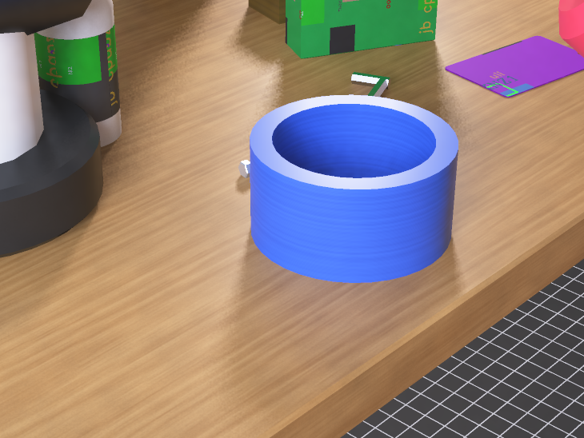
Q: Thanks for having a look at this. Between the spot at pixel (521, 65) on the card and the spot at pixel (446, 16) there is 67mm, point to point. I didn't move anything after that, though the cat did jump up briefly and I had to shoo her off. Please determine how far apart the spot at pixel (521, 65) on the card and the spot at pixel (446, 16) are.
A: 67mm
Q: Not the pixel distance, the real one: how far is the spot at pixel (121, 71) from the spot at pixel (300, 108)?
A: 139mm
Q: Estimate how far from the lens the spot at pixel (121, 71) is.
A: 563mm
